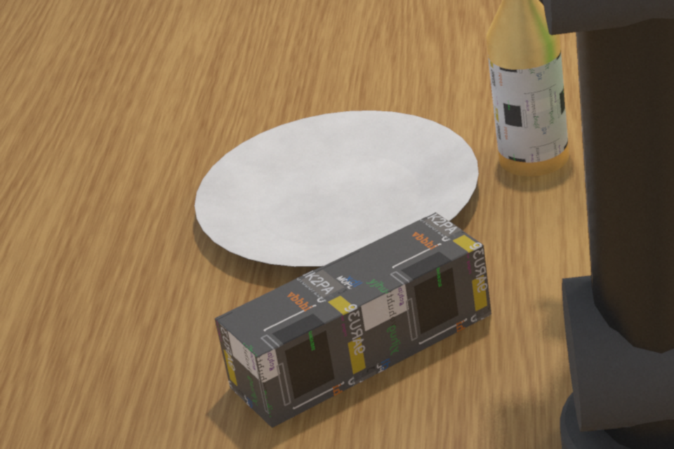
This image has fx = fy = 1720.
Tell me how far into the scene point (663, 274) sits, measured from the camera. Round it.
That's 109 cm.
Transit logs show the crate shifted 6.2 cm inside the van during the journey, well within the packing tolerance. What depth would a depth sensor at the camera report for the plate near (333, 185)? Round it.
That's 159 cm.
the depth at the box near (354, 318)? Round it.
Approximately 132 cm.
